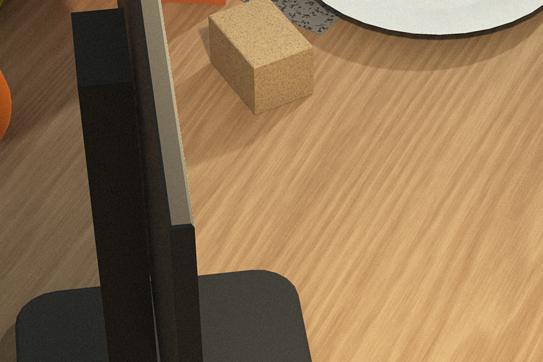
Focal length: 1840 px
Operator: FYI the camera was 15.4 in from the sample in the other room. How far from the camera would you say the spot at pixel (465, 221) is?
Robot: 45.9 in
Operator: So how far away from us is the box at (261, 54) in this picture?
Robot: 48.2 in
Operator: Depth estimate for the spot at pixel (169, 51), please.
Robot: 51 in
